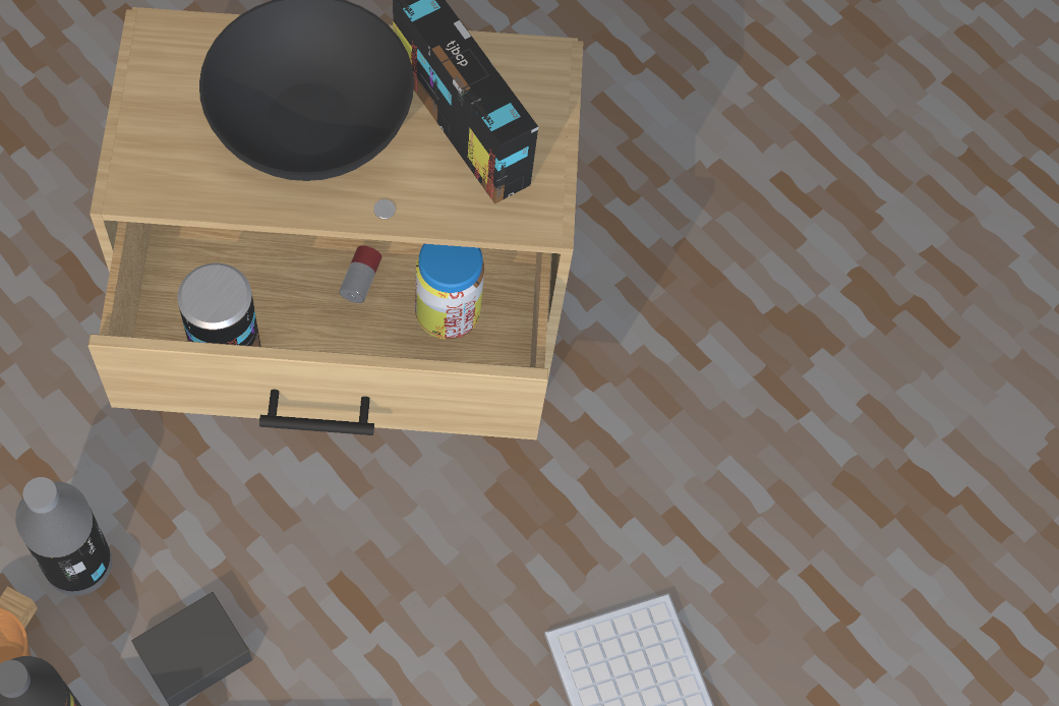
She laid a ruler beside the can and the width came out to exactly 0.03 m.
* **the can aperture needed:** 0.03 m.
